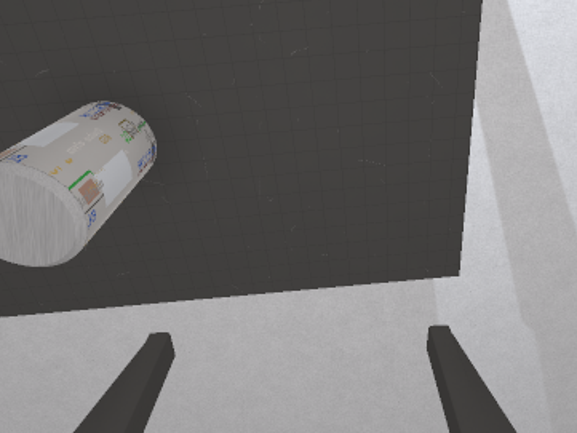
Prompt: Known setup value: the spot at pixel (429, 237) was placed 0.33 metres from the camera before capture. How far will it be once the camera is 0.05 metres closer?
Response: 0.28 metres

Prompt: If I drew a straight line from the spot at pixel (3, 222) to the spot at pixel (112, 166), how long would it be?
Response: 0.05 metres

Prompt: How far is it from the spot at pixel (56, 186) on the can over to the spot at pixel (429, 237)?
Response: 0.26 metres

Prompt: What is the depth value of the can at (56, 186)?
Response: 0.2 metres

